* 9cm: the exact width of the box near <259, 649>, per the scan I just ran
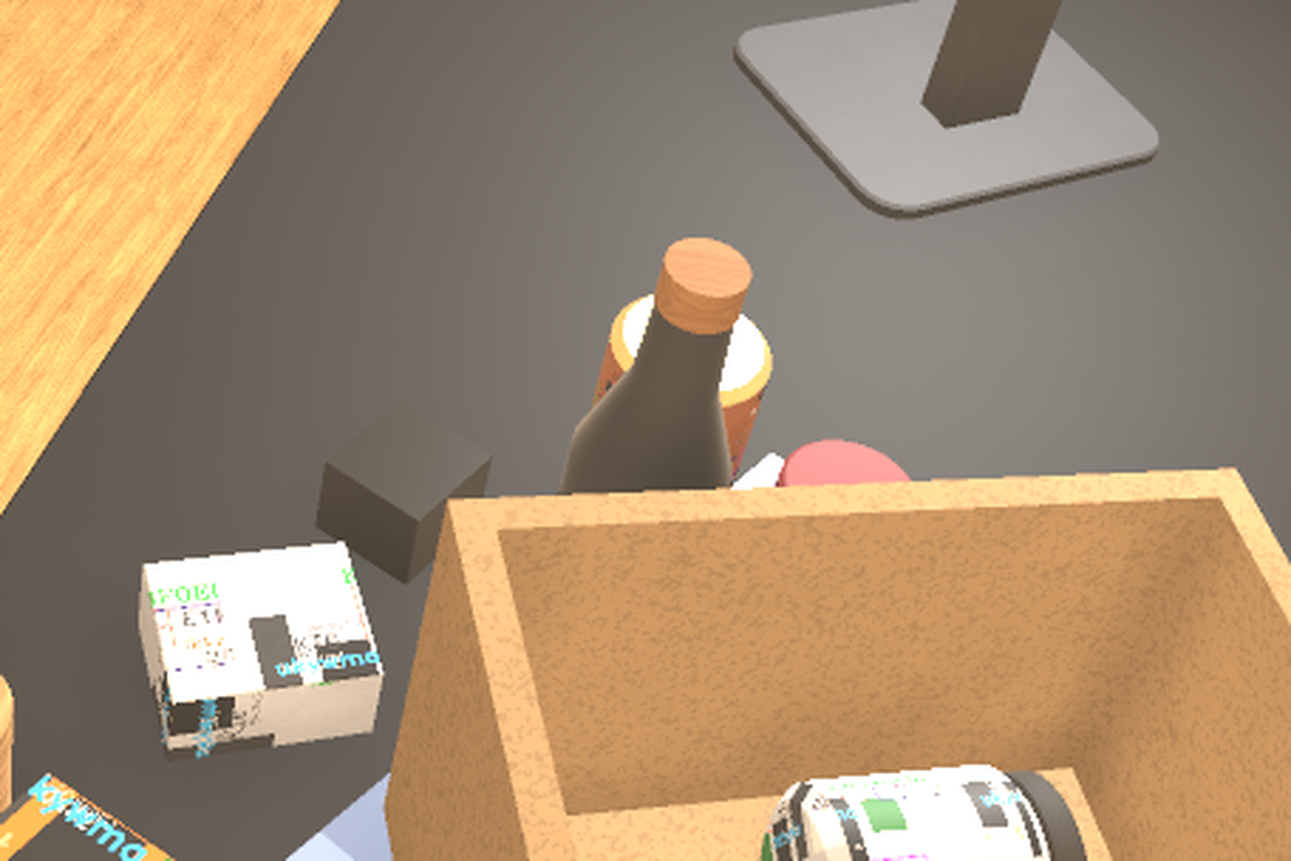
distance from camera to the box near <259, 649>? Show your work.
Actual size ≈ 9.0 cm, as given
Endpoints: (148, 664), (369, 631)
Size in the image = √((369 - 148)² + (664 - 631)²) = 223 px
Focal length ≈ 2160 px
Depth = focal length · actual size / size in the image = 2160 · 9.0 / 223 = 87.2 cm
